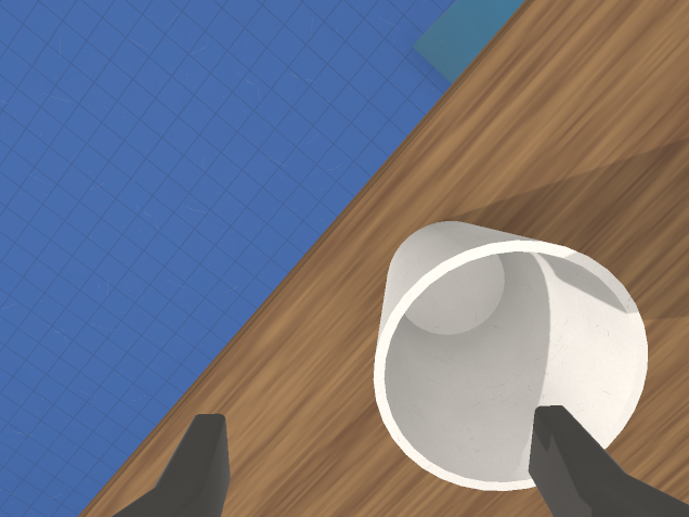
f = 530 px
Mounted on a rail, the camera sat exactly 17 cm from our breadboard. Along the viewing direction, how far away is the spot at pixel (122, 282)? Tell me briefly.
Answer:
It's roughly 115.1 cm from the lens.
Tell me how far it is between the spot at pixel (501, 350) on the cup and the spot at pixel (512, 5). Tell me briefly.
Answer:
44.5 cm or so.
